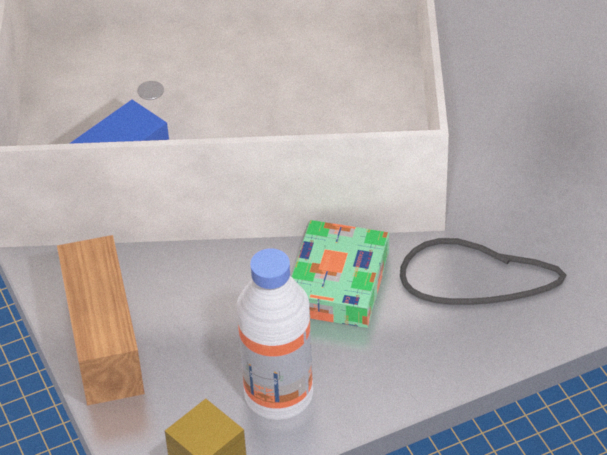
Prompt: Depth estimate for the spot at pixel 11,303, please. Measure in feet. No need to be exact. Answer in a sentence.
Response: The distance from the camera to the spot at pixel 11,303 is 9 ft.

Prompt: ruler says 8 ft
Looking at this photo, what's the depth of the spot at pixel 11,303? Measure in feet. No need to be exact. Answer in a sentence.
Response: The z-distance from the camera to the spot at pixel 11,303 is 8 ft.

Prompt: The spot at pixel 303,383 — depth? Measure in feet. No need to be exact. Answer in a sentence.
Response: The spot at pixel 303,383 has a depth from the camera of 4 ft.

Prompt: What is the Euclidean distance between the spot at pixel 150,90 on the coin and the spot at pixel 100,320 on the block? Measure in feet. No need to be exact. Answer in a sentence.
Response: Between the spot at pixel 150,90 on the coin and the spot at pixel 100,320 on the block, the distance is 1 ft.

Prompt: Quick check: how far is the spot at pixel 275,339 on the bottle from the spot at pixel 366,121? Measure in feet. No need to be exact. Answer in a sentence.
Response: From the spot at pixel 275,339 on the bottle to the spot at pixel 366,121 it is 1 ft.

